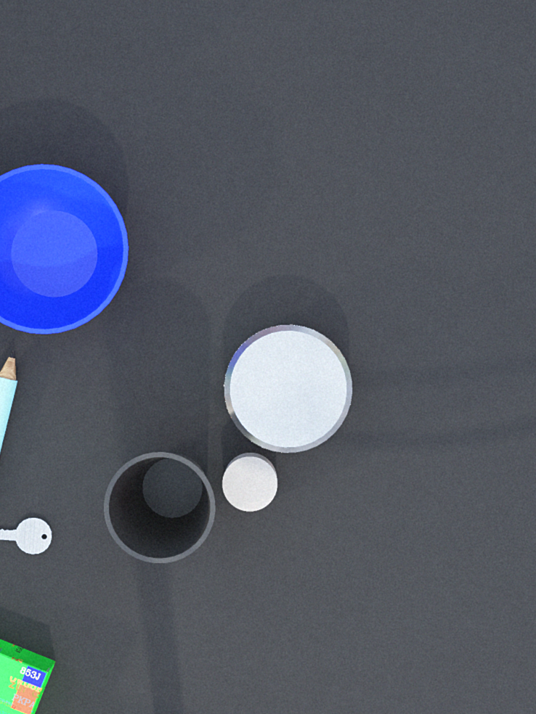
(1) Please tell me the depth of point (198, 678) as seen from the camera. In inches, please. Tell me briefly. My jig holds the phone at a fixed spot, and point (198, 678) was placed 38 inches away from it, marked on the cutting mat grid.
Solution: The answer is 38 inches.
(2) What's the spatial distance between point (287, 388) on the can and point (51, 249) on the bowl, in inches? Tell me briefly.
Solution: 9.3 inches
